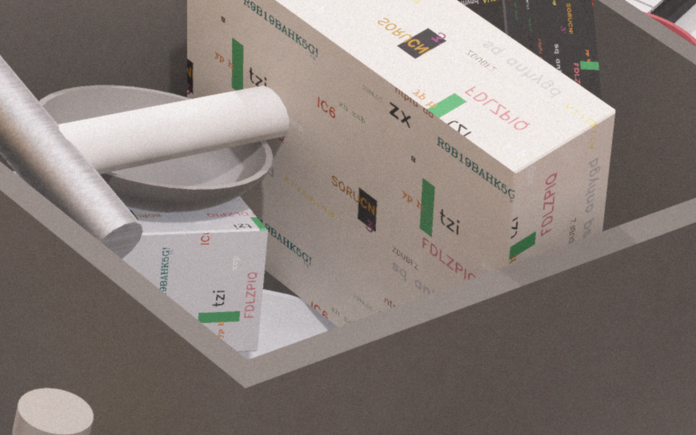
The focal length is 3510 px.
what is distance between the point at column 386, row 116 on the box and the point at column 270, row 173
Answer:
0.11 meters
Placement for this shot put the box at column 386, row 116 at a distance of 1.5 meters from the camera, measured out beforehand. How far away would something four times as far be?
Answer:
6 meters
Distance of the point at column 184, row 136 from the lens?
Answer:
1.51 meters
